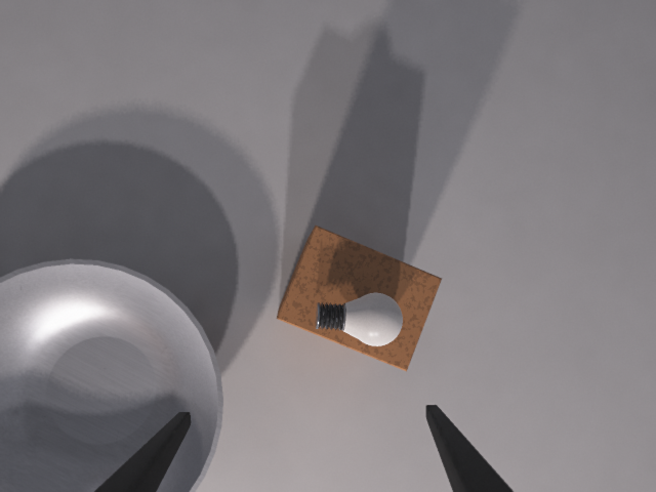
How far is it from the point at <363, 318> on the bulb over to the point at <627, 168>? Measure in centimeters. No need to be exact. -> approx. 28 centimetres
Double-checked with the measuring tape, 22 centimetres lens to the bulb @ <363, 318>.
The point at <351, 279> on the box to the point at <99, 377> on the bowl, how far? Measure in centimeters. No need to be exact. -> approx. 20 centimetres
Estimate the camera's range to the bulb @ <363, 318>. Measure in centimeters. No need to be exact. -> 22 centimetres
